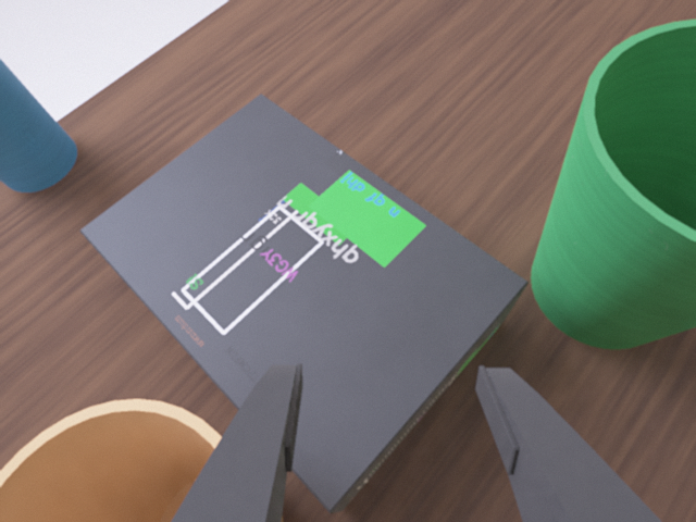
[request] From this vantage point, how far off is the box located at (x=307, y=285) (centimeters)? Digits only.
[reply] 18.5
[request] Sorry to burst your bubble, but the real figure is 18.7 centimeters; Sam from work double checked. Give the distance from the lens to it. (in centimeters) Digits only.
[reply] 18.7
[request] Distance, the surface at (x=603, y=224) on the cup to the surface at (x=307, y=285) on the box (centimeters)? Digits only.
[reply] 10.7
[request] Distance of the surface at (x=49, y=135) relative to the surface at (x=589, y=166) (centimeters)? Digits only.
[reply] 28
